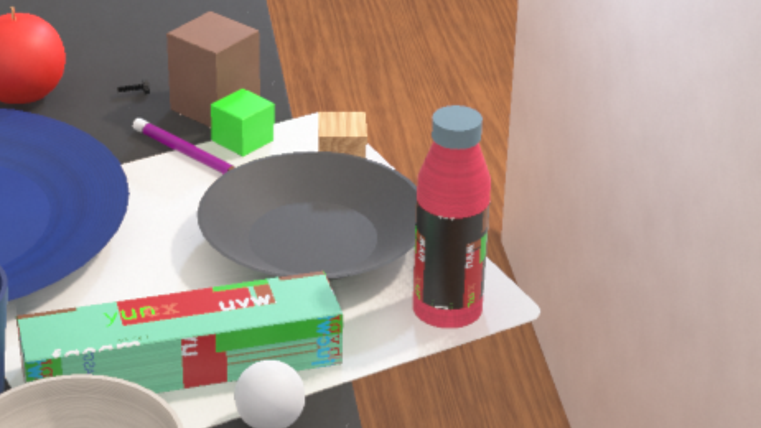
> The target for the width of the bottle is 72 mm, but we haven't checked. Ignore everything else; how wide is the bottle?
45 mm
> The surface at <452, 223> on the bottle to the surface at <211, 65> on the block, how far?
297 mm
